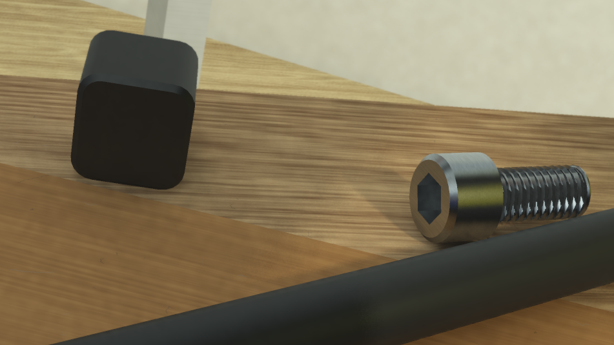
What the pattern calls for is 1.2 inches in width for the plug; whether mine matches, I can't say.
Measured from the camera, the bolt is 16.5 inches away.
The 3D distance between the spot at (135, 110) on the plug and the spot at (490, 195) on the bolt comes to 4.8 inches.
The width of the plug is 1.5 inches.
